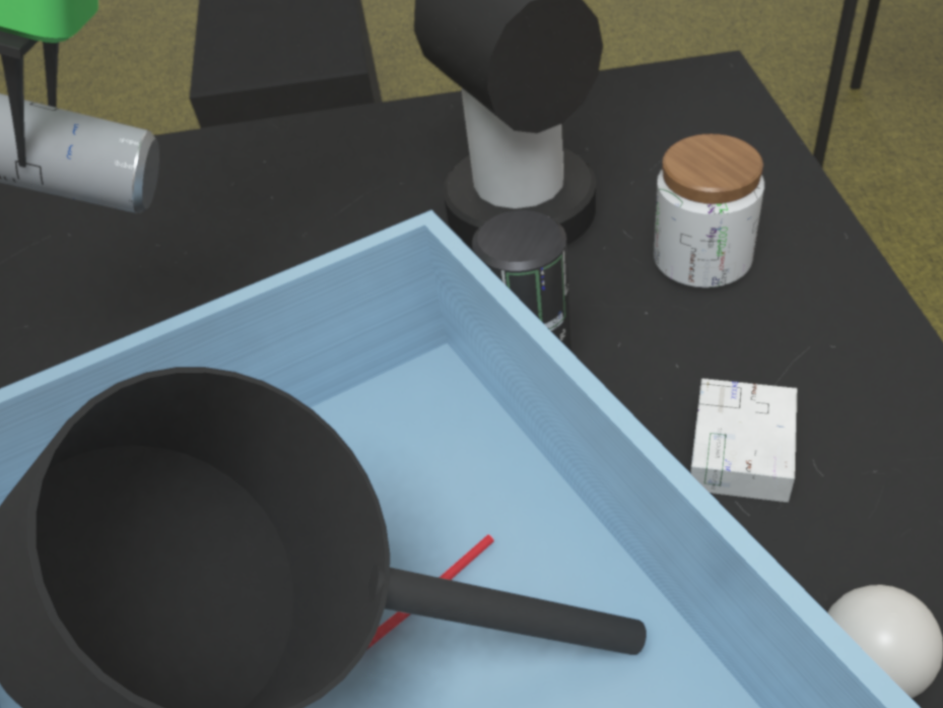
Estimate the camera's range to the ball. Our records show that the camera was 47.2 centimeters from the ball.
47.2 centimeters
